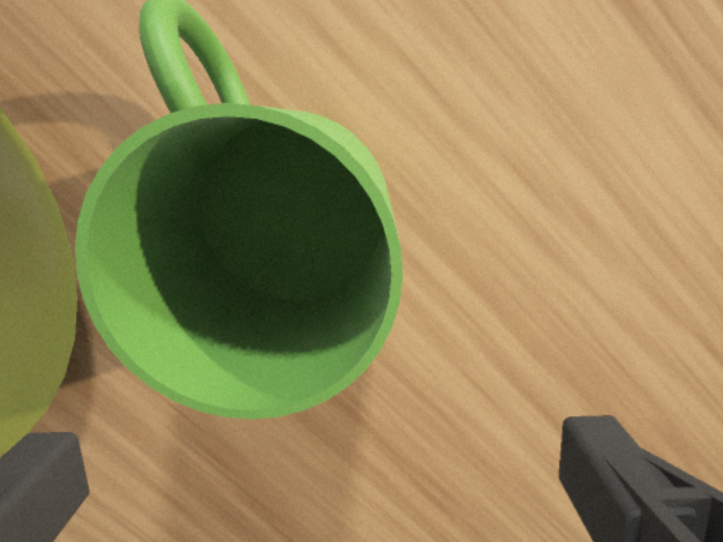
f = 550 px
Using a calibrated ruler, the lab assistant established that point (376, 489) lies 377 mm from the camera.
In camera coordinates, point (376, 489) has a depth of 377 mm.
